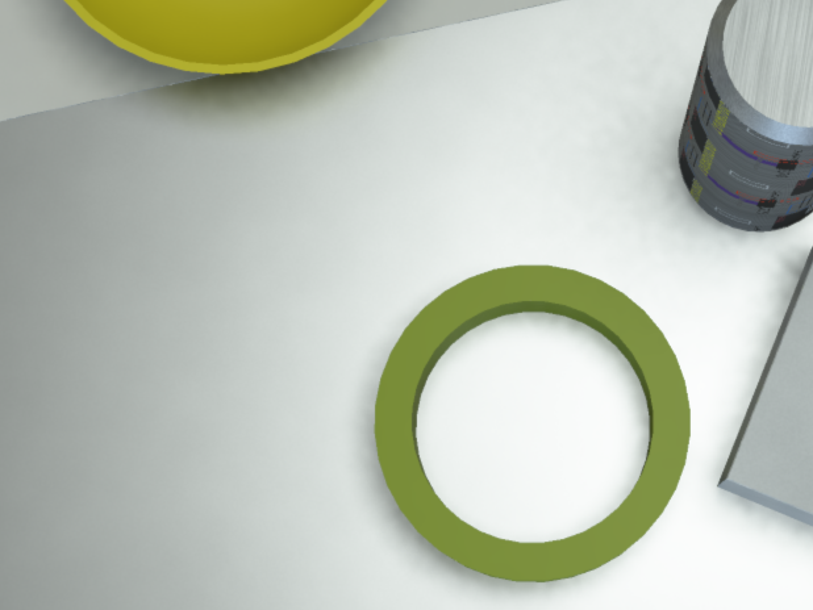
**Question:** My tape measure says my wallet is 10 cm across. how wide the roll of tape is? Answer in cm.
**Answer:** 10

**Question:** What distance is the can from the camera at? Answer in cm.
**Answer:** 55

